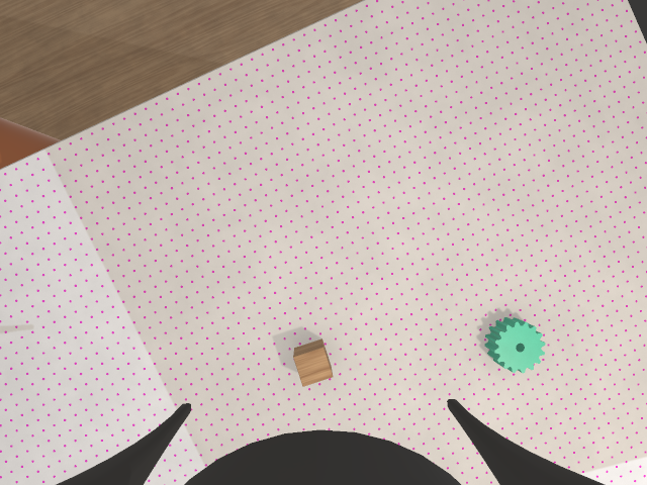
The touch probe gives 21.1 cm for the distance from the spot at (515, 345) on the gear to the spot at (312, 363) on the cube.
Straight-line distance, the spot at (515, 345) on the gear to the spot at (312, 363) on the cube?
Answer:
21.1 cm
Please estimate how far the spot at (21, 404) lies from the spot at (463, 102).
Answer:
56.9 cm
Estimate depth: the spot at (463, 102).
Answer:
40.5 cm
